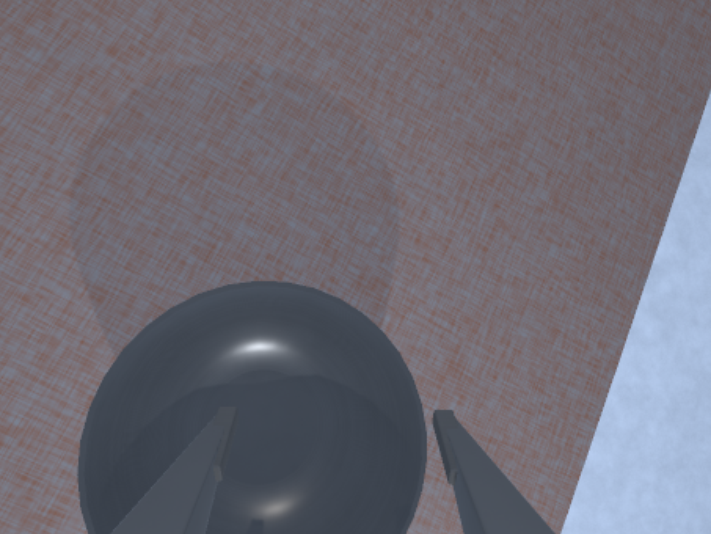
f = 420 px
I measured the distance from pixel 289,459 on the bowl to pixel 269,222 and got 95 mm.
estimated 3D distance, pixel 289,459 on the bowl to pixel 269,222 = 95 mm
